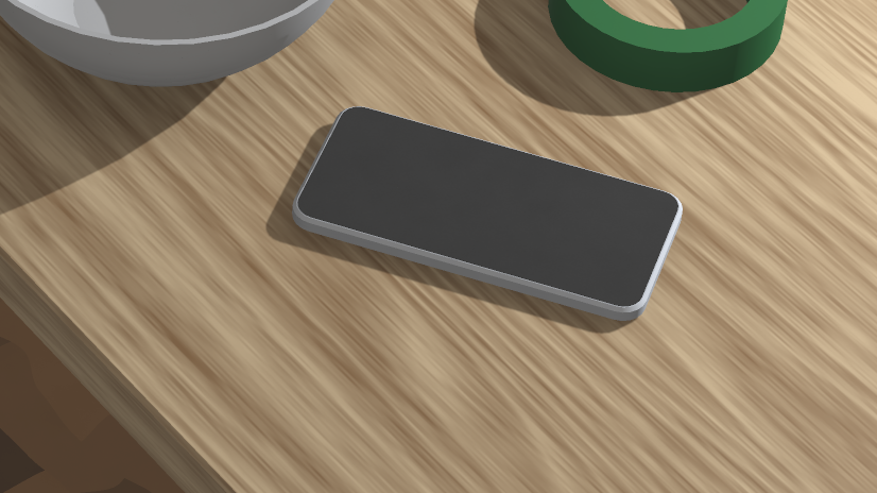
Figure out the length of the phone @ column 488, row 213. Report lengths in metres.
It's about 0.15 metres long.
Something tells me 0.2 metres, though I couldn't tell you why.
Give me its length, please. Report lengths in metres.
close to 0.15 metres
